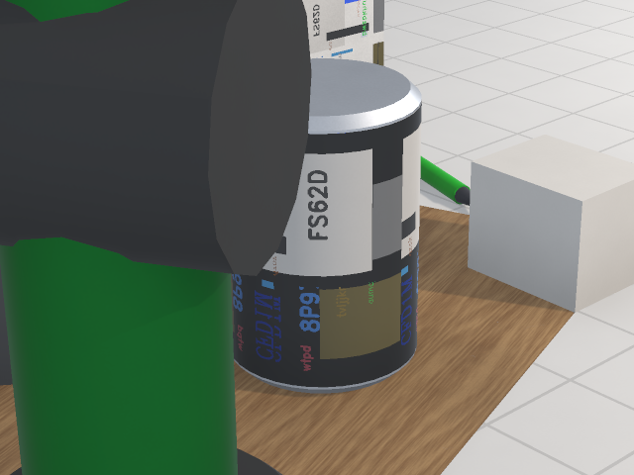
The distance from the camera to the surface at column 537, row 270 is 64 cm.
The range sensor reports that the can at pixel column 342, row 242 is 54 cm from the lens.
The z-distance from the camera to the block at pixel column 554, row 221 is 62 cm.
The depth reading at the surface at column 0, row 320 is 57 cm.
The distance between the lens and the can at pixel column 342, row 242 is 54 cm.
